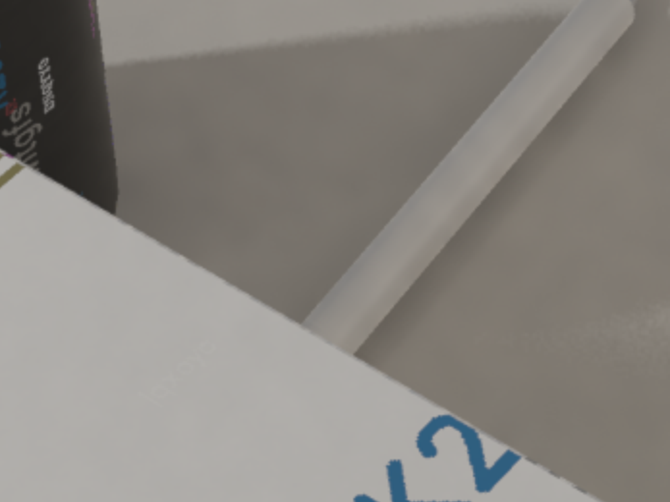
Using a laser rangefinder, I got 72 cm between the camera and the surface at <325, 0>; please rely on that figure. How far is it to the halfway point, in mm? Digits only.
360
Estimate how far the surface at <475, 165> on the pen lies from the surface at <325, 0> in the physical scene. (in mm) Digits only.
77
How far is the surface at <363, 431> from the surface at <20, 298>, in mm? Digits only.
39
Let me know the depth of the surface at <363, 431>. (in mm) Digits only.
288
